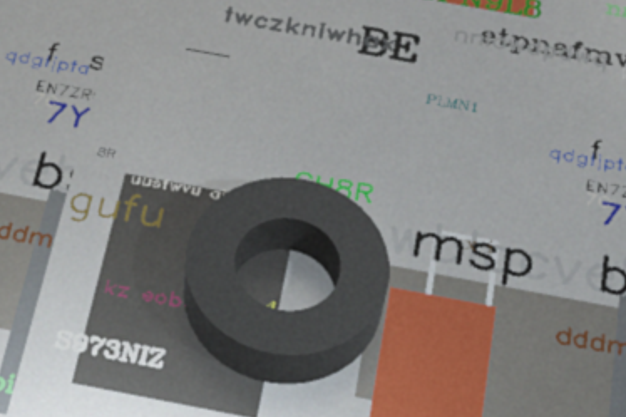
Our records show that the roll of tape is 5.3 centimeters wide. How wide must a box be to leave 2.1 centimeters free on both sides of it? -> That comes to 9.5 centimeters.
